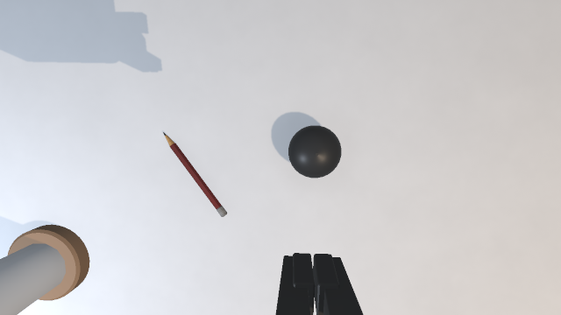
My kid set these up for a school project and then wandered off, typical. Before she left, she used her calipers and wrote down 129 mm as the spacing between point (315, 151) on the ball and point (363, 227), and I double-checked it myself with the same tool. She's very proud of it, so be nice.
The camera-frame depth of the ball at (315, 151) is 290 mm.
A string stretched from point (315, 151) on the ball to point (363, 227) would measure 129 mm.
